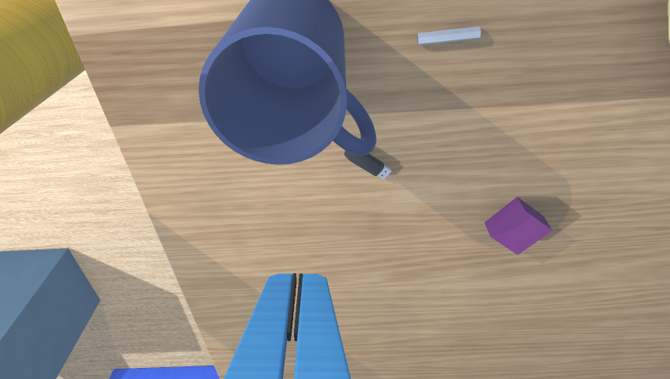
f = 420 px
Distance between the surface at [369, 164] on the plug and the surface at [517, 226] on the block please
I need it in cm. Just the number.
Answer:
14.3
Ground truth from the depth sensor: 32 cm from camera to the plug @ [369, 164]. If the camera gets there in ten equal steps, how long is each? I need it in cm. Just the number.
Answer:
3.2
